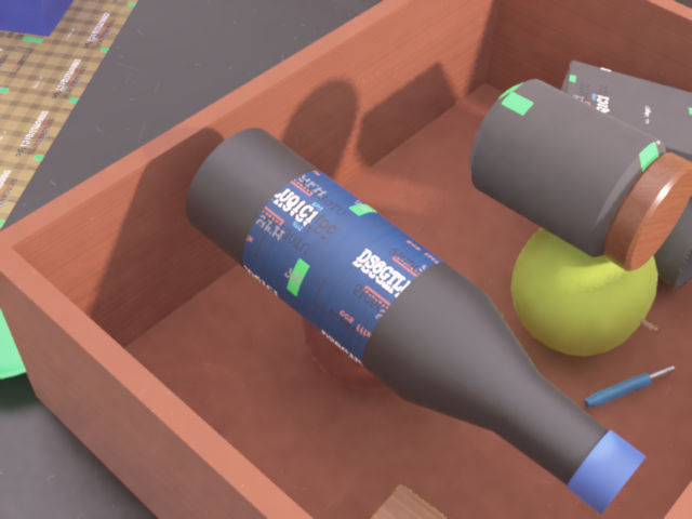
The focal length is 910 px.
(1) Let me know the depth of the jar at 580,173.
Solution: approximately 42.3 cm
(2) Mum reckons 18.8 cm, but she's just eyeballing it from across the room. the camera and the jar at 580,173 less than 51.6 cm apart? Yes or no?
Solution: yes
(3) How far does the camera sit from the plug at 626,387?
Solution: approximately 49.7 cm
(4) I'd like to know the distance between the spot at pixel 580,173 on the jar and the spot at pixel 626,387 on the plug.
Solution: approximately 14 cm
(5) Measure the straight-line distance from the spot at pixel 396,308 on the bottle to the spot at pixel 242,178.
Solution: approximately 9.7 cm
